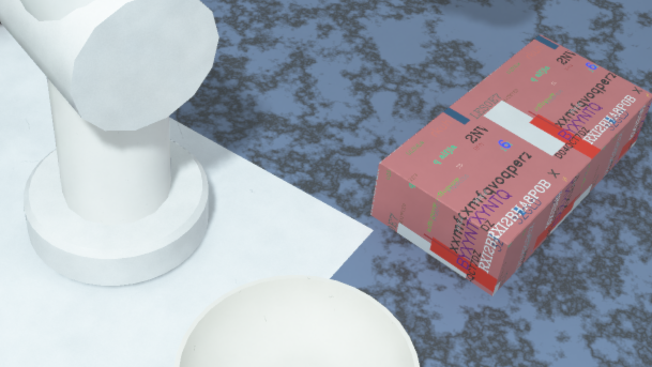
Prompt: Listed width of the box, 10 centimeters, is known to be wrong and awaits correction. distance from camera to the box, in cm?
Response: roughly 70.5 cm

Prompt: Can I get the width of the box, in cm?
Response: roughly 11.9 cm

